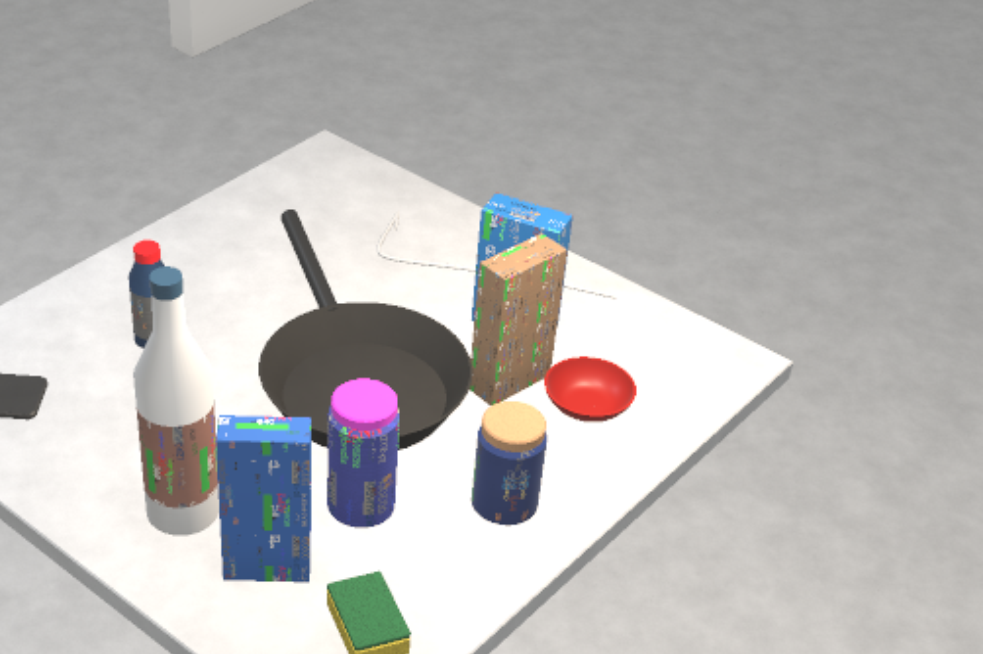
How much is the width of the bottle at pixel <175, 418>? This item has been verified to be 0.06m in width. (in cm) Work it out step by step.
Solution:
Actual size = 6.0 cm, as given
There's nothing to calculate: the width is 6.0 cm.
